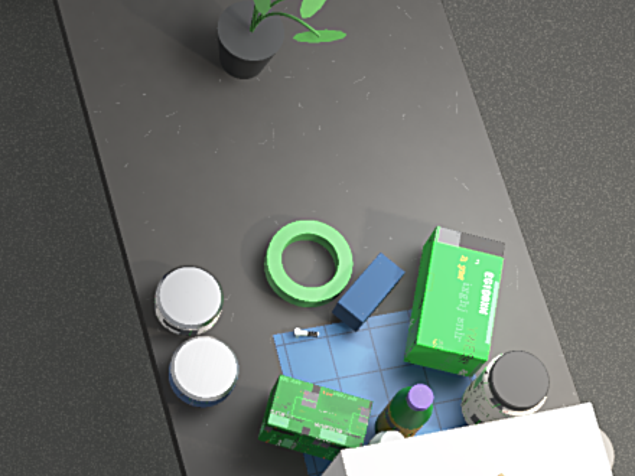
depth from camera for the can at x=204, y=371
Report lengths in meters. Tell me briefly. The camera is 2.09m from the can at x=204, y=371.
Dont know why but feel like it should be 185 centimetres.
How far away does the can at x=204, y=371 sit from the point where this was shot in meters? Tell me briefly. It's 2.09m away.
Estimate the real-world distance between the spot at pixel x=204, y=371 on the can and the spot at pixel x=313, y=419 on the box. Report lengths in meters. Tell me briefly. Around 0.15m, point to point.
